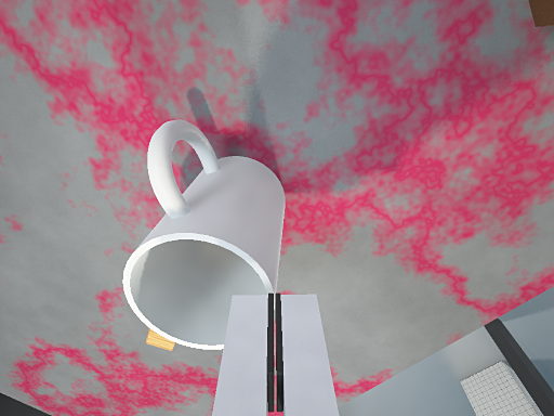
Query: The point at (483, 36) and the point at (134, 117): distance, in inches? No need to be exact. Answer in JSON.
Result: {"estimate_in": 8}
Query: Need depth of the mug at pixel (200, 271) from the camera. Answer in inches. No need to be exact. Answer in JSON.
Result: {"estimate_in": 8}
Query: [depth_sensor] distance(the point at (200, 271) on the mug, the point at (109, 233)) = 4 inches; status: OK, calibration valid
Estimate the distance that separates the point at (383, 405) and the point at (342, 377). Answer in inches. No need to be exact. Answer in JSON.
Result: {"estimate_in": 65}
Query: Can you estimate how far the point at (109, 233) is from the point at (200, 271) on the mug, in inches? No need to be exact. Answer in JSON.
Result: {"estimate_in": 4}
